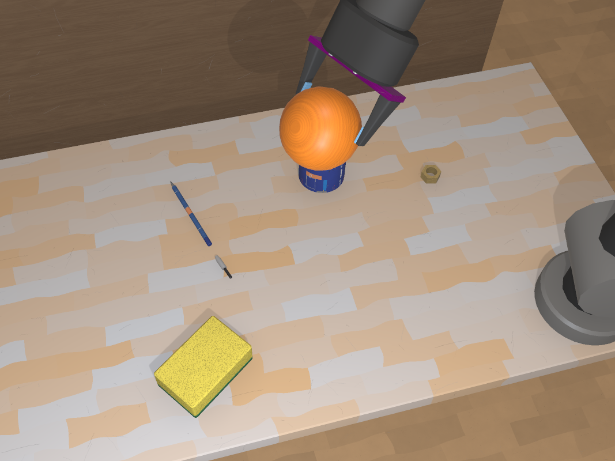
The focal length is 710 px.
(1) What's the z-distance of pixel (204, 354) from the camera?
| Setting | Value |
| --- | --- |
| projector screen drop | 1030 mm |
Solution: I'd say 874 mm.
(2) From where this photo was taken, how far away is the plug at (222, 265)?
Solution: About 979 mm from the camera.
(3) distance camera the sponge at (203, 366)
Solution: I'd say 865 mm.
